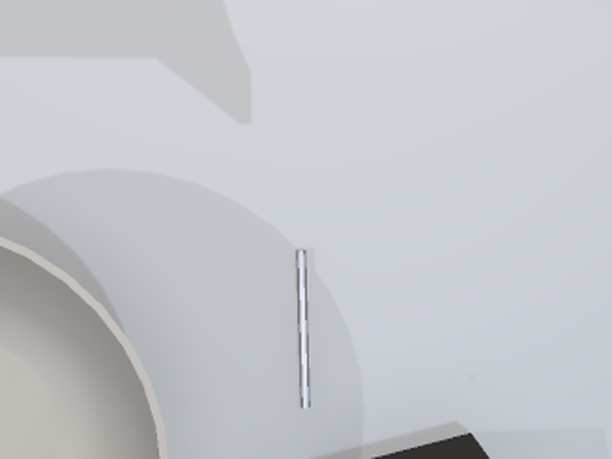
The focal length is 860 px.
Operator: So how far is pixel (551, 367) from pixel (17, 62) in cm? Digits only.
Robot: 25.7
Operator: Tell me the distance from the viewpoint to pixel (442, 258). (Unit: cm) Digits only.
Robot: 36.2
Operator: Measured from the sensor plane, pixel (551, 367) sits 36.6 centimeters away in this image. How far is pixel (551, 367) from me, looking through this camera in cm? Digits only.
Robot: 36.6
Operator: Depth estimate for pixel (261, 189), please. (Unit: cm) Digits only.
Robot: 35.9
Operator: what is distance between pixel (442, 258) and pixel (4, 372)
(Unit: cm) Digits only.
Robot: 19
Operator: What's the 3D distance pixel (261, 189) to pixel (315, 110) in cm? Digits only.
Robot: 4
